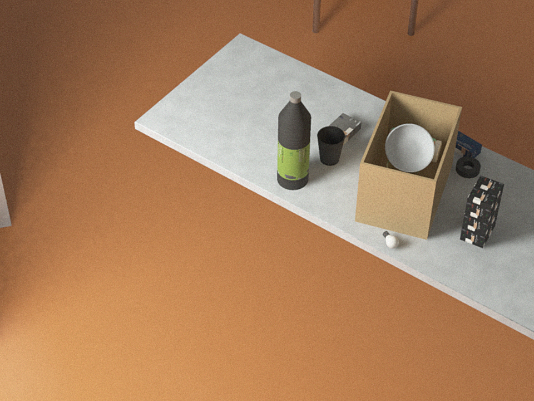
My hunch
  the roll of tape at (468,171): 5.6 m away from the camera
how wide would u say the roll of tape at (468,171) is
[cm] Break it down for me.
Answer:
Depth ≈ 333.1 cm
Edges: (455, 167), (480, 167)
Span in the image = 480 - 455 = 25 px
Focal length ≈ 1190 px
Physical span = depth · span in the image / focal length = 333.1 · 25 / 1190 = 7.0 cm
